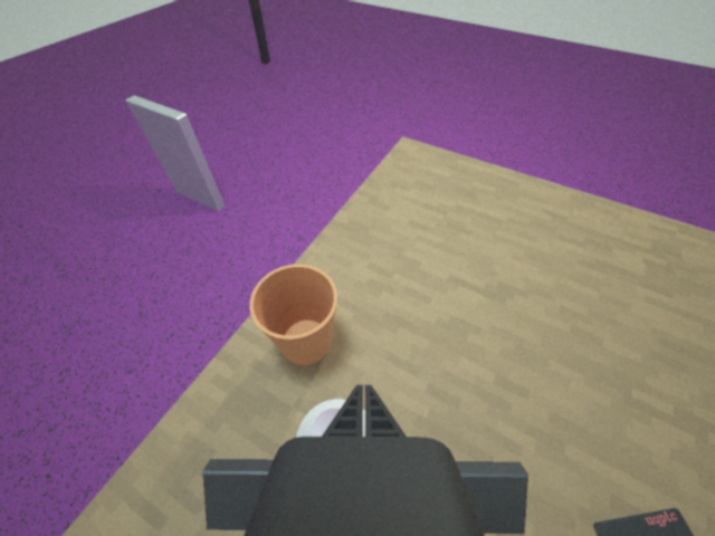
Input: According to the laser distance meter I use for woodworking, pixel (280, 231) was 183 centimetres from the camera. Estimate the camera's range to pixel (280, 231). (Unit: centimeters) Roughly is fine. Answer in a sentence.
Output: Pixel (280, 231) has a depth from the camera of 183 centimetres.
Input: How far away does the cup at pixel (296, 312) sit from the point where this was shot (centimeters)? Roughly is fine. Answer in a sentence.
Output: The cup at pixel (296, 312) is at a depth of 41 centimetres.
